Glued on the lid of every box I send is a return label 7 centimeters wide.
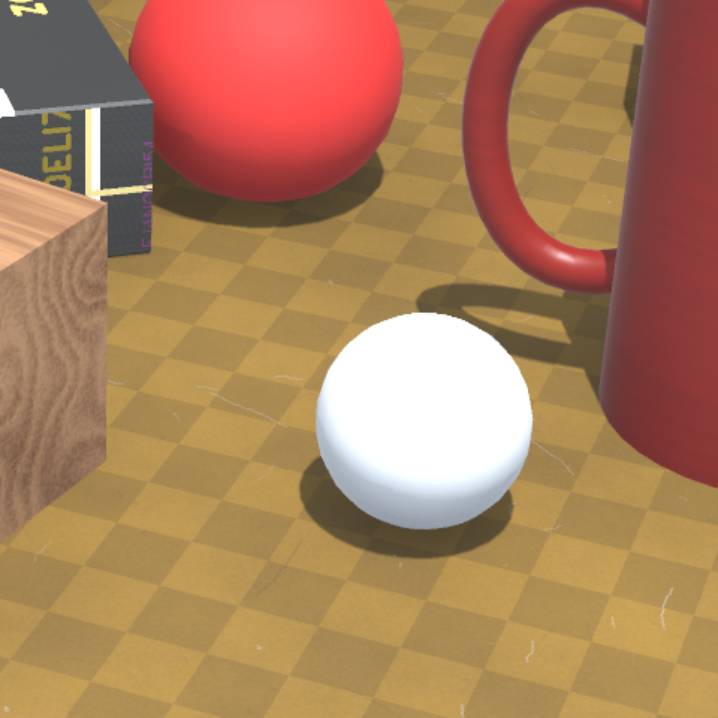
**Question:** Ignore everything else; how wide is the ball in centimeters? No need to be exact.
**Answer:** Probably around 4 centimeters.

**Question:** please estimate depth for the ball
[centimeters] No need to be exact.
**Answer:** Around 45 centimeters.

